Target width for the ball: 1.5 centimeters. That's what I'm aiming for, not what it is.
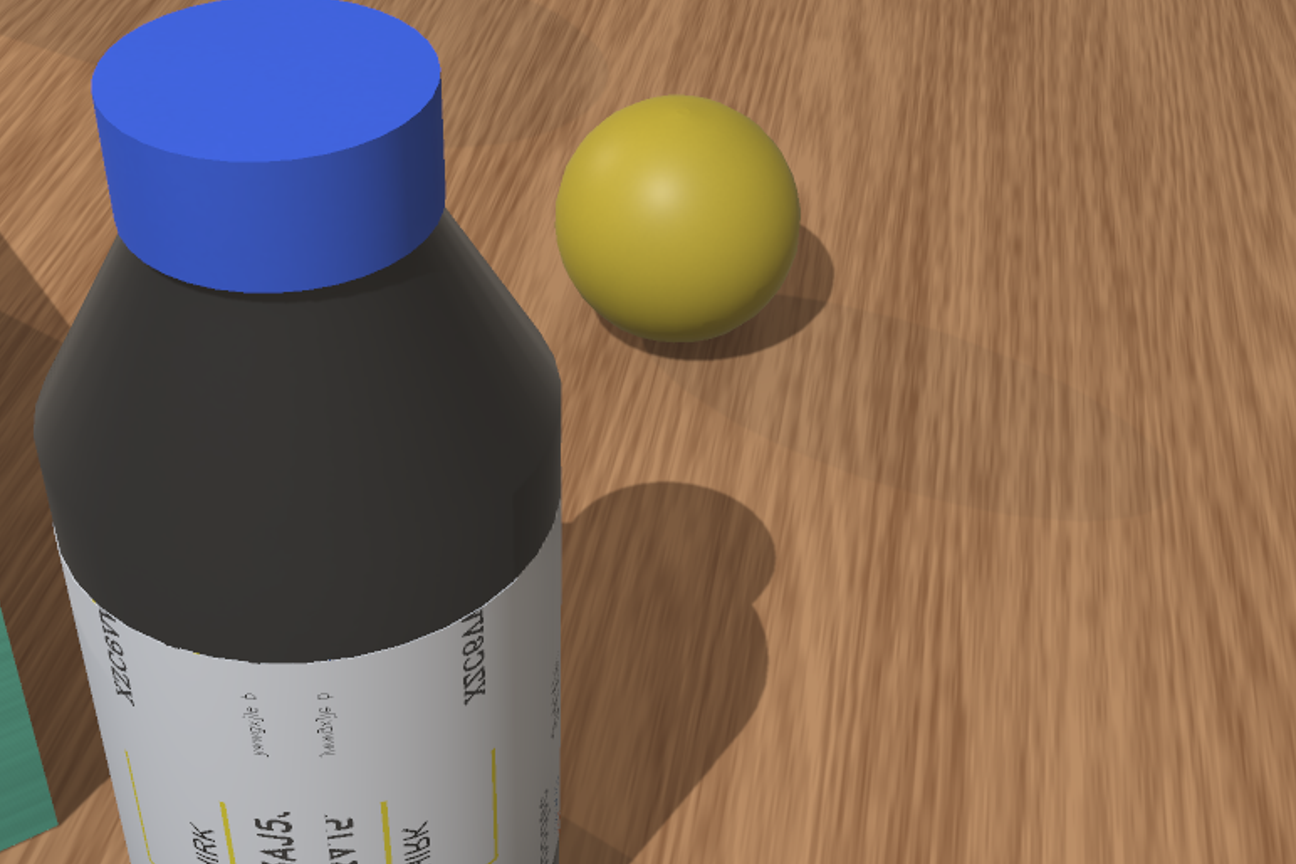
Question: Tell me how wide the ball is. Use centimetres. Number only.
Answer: 4.1

